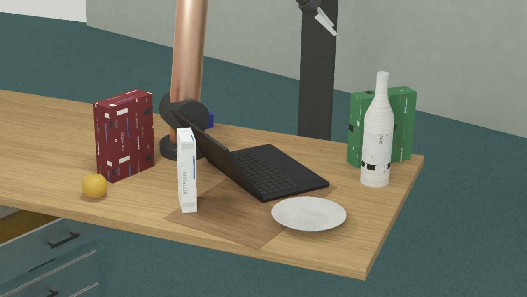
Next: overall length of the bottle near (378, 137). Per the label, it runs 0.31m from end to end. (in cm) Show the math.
Actual size: about 31.0 cm (as stated)
So the length is 31.0 cm.
